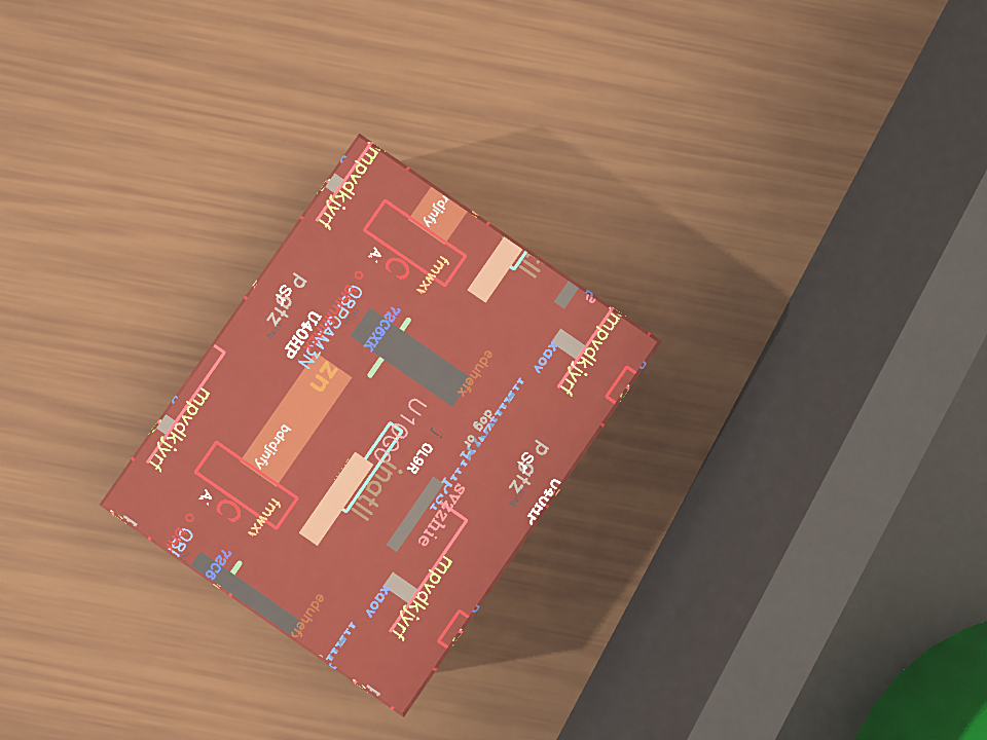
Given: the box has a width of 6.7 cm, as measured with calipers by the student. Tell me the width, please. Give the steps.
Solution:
Actual size ≈ 6.7 cm, as given
So the width is 6.7 cm.
